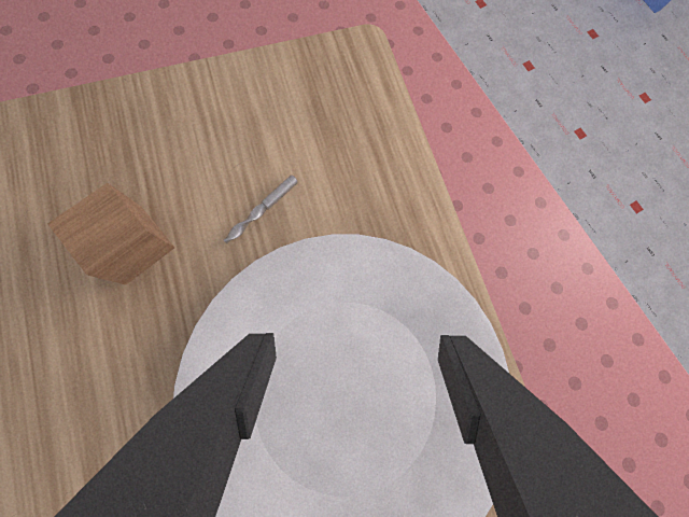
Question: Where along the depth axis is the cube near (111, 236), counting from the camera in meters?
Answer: 0.201 m

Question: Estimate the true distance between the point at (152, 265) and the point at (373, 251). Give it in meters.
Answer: 0.151 m

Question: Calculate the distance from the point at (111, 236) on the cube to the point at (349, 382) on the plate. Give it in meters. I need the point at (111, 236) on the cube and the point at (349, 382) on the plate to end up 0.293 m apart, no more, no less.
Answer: 0.168 m

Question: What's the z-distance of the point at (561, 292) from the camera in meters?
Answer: 0.251 m

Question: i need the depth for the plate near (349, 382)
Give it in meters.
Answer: 0.225 m

